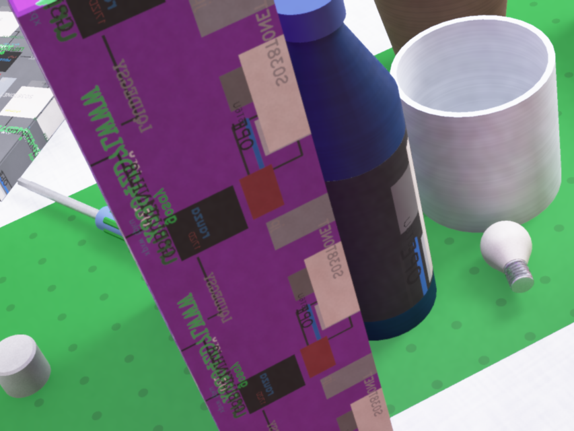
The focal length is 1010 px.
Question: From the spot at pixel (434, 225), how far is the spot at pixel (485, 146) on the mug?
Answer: That's roughly 69mm.

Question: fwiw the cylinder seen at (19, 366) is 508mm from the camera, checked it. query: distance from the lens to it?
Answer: It's 508mm, as stated.

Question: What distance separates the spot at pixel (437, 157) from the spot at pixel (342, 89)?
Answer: I get 116mm.

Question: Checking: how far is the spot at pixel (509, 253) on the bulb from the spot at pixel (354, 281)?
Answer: I get 81mm.

